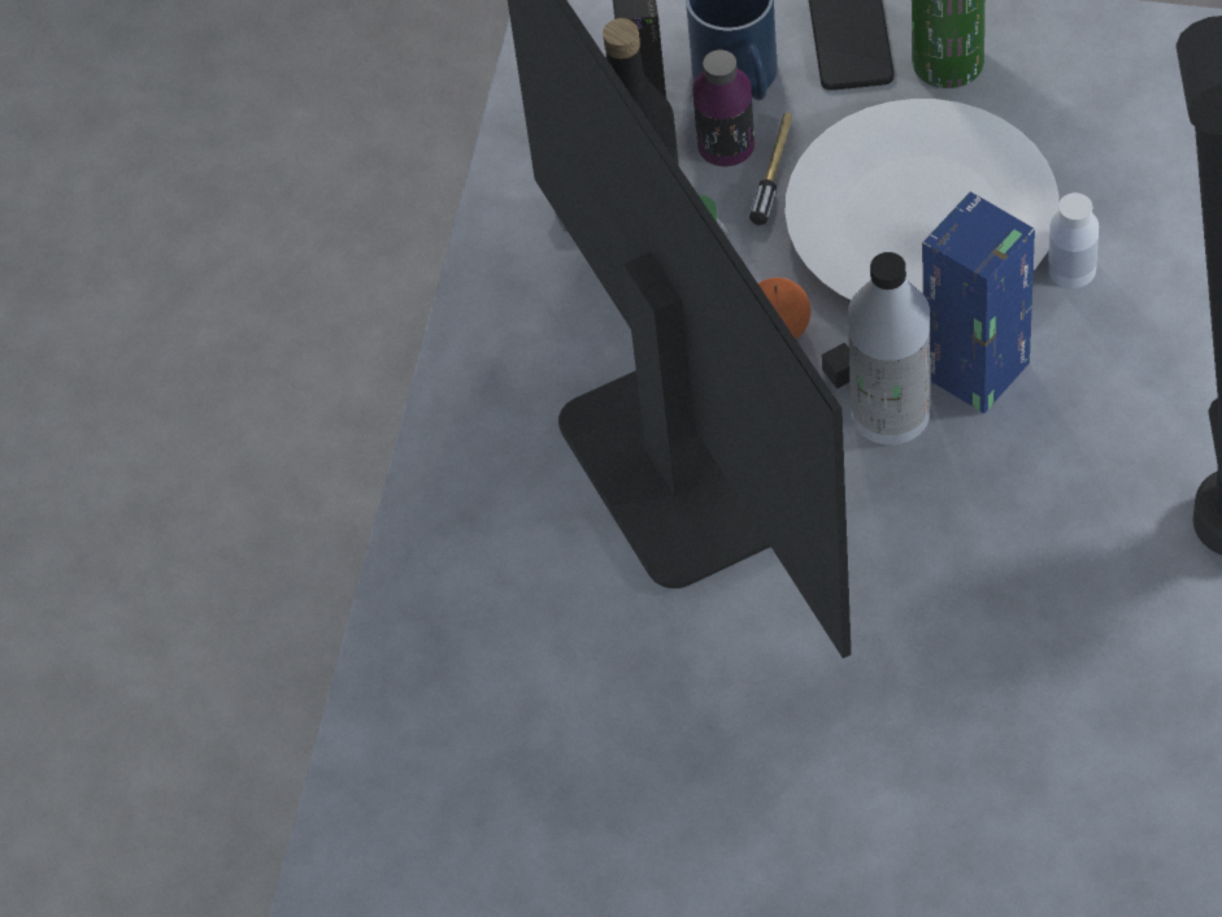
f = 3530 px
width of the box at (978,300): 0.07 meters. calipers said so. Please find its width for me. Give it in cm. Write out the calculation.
True size = 7.0 cm (as stated)
Answer: 7.0 cm
